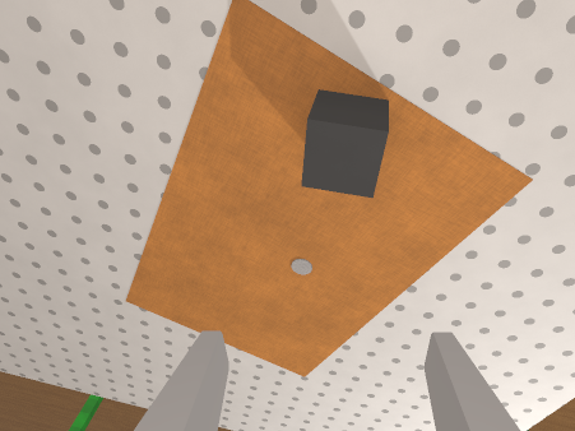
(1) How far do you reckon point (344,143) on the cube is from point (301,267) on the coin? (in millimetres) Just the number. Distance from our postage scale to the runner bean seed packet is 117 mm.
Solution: 182
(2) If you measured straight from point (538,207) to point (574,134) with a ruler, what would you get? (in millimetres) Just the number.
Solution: 65
